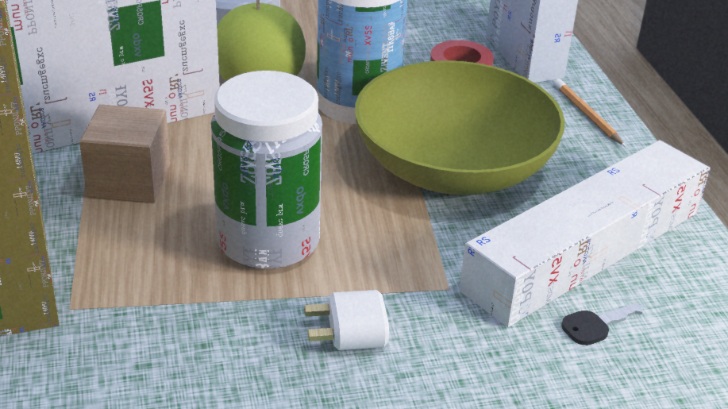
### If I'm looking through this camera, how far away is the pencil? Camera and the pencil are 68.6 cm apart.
68.6 cm

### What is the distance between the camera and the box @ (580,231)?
54.5 cm

